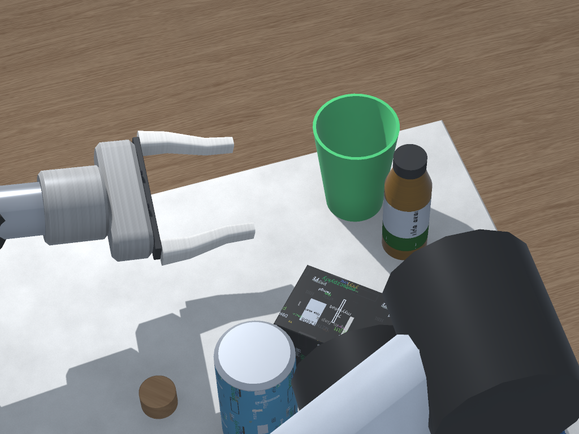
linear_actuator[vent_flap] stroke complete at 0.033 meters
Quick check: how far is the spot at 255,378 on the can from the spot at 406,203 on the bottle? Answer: about 0.24 meters
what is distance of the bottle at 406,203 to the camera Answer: about 1.274 meters
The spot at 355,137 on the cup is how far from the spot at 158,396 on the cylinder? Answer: about 0.318 meters
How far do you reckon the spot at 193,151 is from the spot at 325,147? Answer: about 0.12 meters
